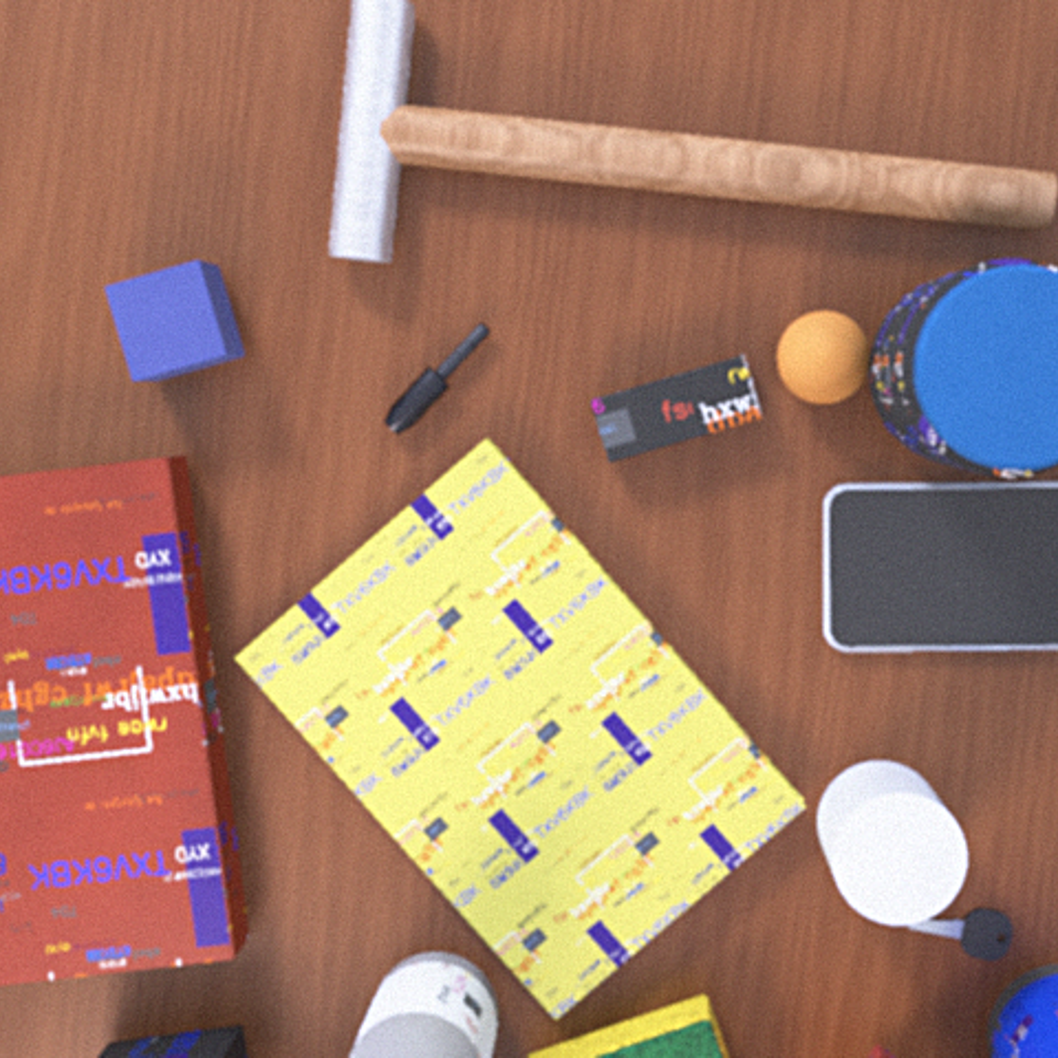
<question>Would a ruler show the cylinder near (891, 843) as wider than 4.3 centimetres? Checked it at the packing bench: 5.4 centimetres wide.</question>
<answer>Yes</answer>
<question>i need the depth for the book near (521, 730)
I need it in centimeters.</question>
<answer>89.7</answer>
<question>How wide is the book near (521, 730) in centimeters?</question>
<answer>15</answer>
